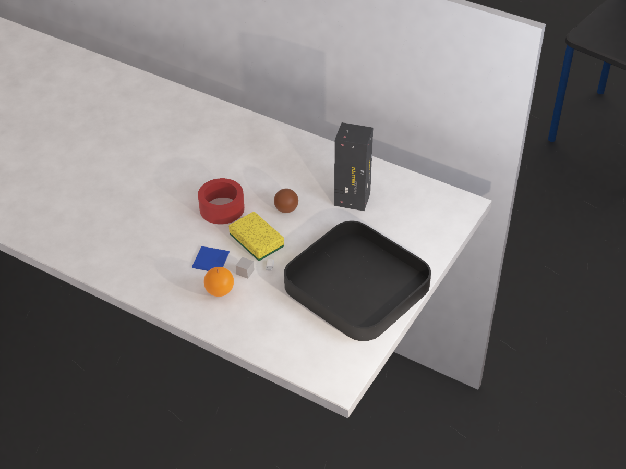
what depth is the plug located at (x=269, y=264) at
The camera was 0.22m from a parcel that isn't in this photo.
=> The depth of the plug located at (x=269, y=264) is 2.24m.
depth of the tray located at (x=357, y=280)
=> The camera sees the tray located at (x=357, y=280) at a depth of 2.21m.
